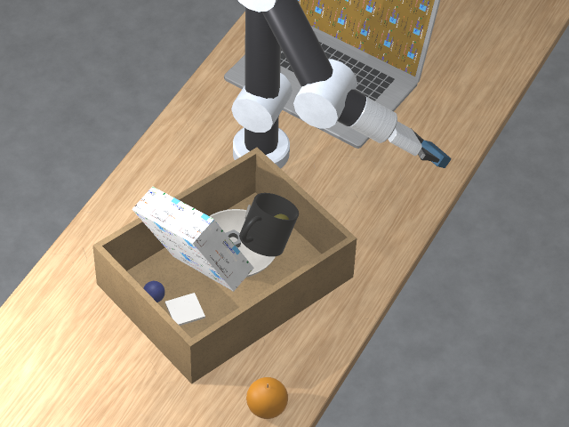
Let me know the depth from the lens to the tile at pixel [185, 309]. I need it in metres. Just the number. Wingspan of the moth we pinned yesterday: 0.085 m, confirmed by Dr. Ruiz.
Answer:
3.1
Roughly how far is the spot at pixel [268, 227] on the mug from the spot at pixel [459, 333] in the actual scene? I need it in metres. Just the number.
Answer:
1
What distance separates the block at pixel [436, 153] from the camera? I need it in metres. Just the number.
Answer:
3.2
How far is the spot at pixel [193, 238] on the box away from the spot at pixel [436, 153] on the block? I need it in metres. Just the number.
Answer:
0.5
